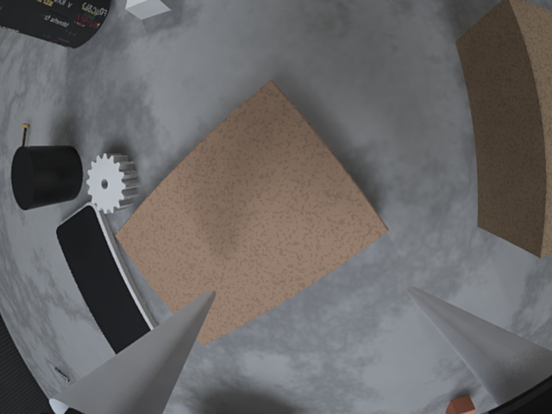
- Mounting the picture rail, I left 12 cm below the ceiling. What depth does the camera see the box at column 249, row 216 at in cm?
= 13
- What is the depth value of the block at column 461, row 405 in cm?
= 14
